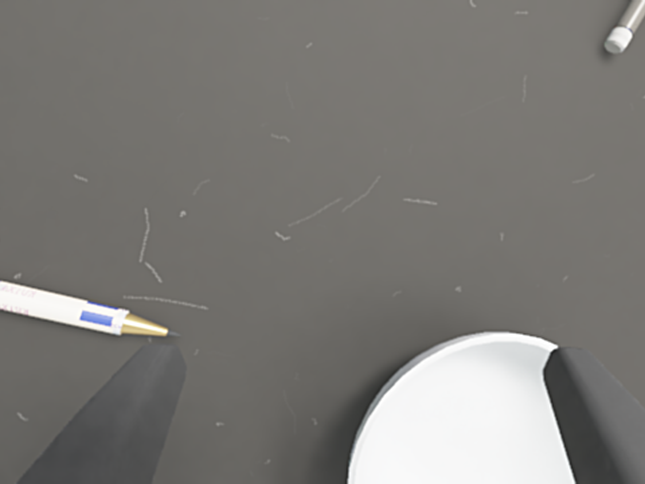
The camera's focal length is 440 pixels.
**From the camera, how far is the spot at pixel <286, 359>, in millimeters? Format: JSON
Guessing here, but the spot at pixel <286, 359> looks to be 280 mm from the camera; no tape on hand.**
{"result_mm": 226}

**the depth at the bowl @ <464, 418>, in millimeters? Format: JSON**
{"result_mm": 243}

